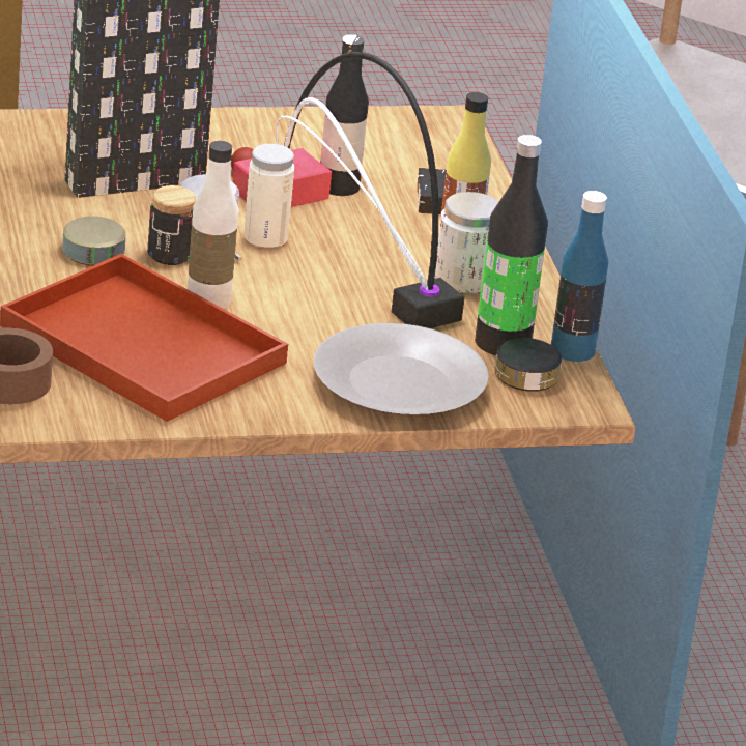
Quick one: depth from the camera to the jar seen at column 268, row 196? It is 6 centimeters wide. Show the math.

Actual size ~ 6.0 cm (your figure)
Opposite edges: (248, 194), (290, 198)
Size in the image = sqrt((290 - 248)**2 + (198 - 194)**2) = 42 px
Focal length ~ 3340 px
Depth = focal length * actual size / size in the image = 3340 * 6.0 / 42 = 477.1 cm
